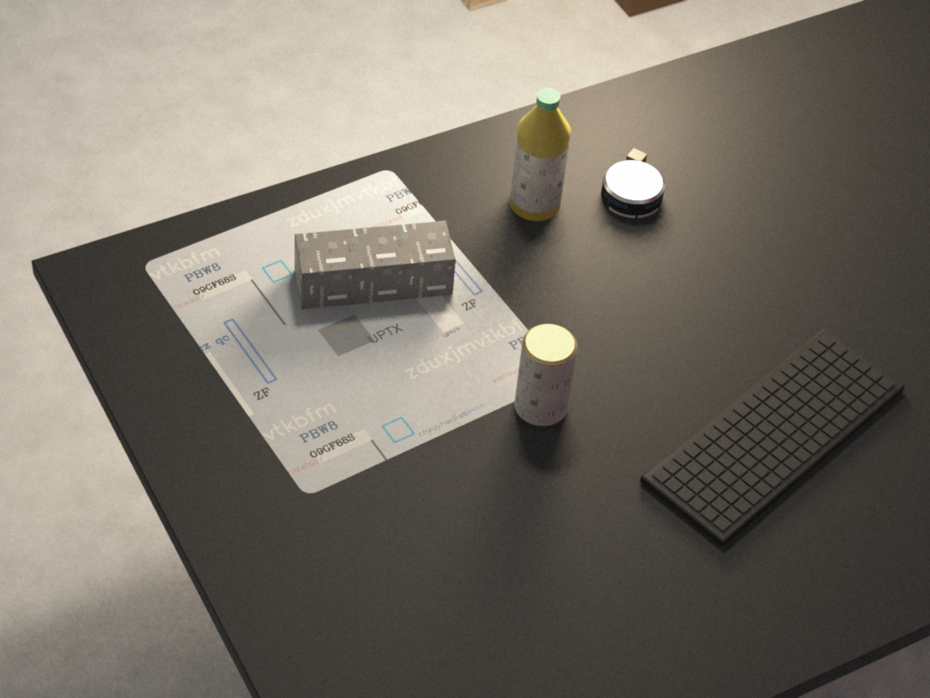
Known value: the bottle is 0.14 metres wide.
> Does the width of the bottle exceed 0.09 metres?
Yes.
